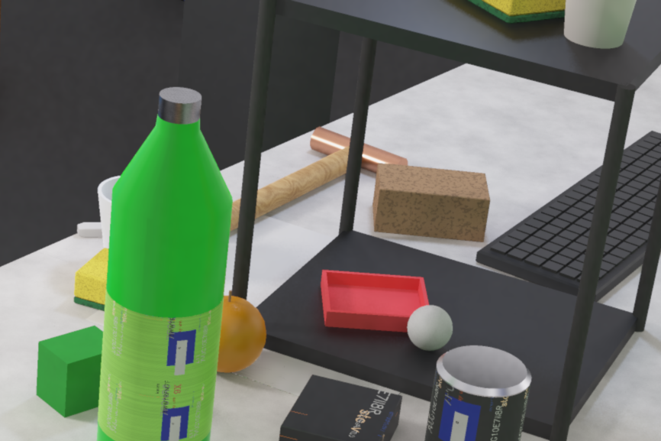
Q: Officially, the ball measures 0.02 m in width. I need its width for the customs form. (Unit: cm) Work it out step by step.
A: Actual size ≈ 2.0 cm (as stated)
So the width is 2.0 cm.
